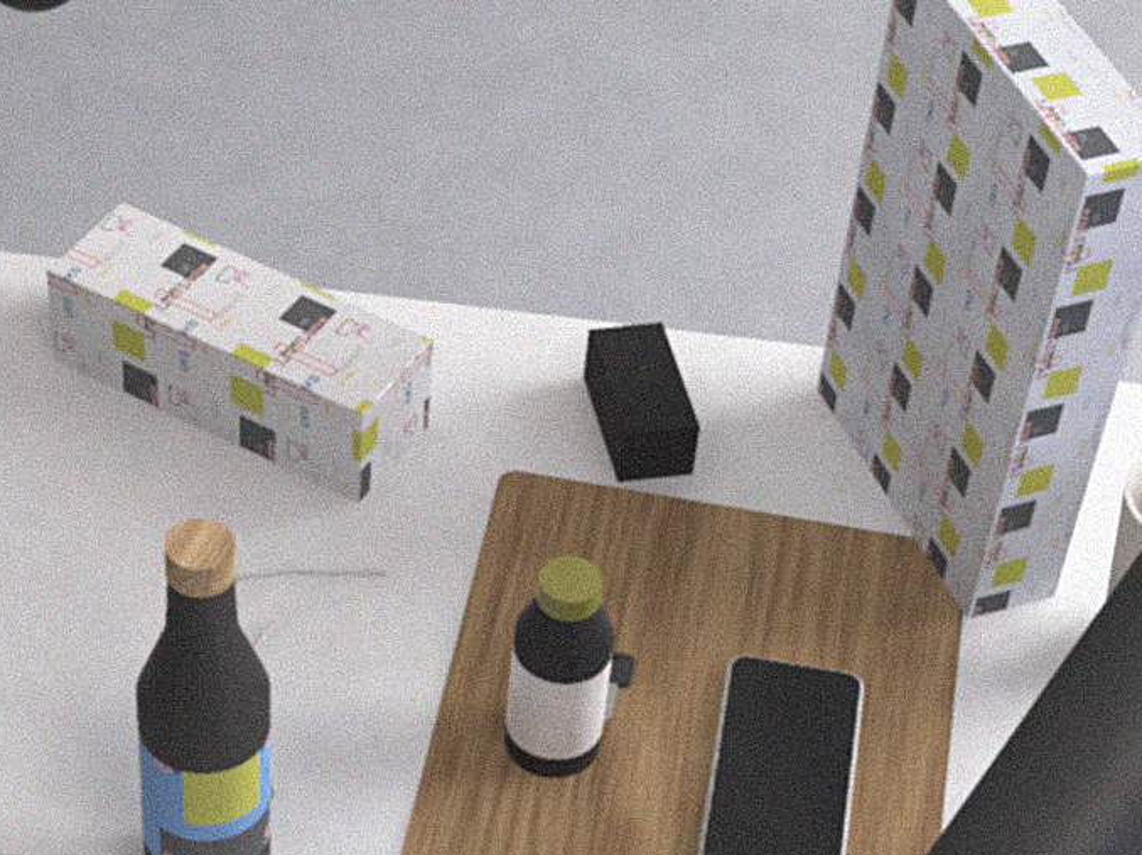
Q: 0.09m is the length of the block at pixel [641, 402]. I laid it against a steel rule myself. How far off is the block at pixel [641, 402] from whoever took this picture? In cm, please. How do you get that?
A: Physical size = 9.0 cm (your figure)
Endpoints: (617, 327), (665, 476)
Size in the image = √((665 − 617)² + (476 − 327)²) = 157 px
Focal length ≈ 2860 px
Depth = focal length × physical size ÷ size in the image = 2860 × 9.0 ÷ 157 = 163.9 cm
